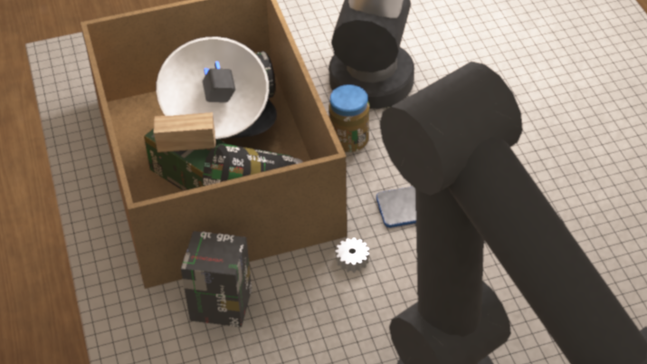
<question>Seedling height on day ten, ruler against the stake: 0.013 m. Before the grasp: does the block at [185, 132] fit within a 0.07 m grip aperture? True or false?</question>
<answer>True</answer>
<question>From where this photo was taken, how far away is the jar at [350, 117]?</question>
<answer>It's roughly 1.84 m from the lens.</answer>
